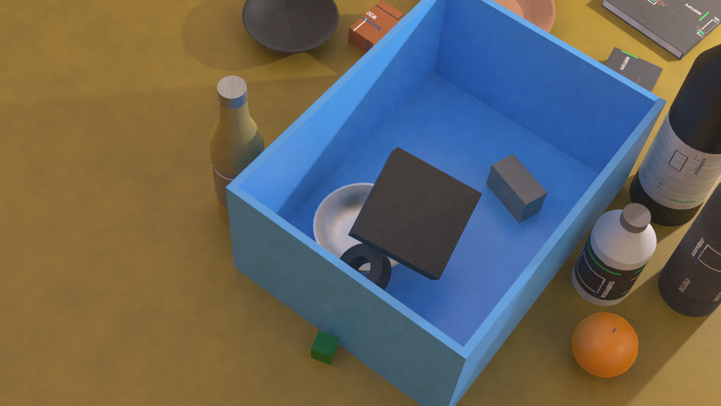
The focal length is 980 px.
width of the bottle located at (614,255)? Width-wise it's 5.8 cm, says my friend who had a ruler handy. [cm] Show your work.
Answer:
True size = 5.8 cm (from the question)
Answer: 5.8 cm
